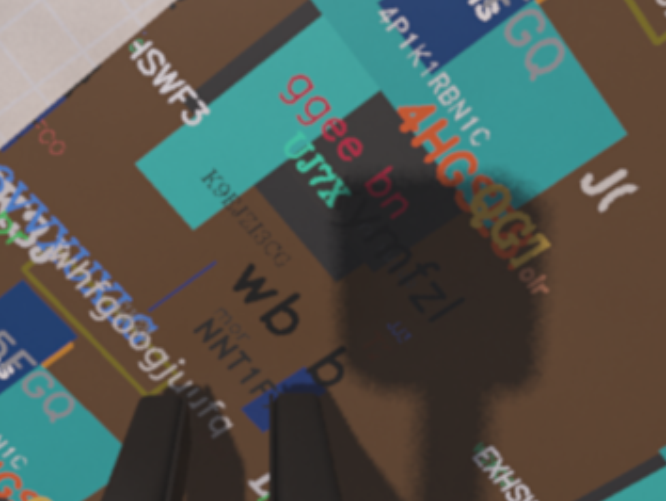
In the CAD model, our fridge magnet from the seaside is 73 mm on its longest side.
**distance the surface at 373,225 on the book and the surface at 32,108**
74 mm

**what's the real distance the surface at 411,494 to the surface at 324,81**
95 mm

